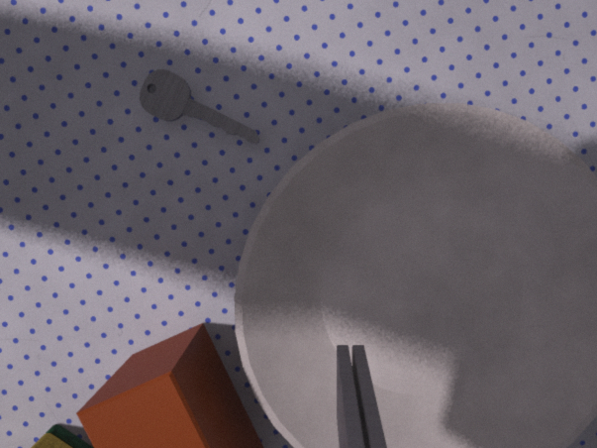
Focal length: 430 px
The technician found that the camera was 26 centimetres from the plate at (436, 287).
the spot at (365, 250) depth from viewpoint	25.7 centimetres
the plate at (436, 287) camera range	26 centimetres
